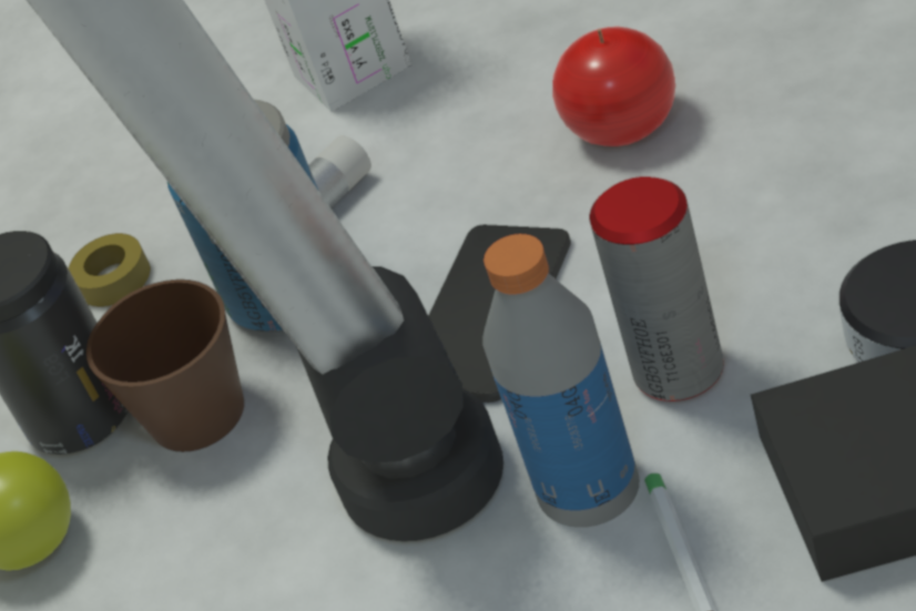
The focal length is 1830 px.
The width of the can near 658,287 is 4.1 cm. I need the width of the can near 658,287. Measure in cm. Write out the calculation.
Real span ≈ 4.1 cm (from the question)
Answer: 4.1 cm
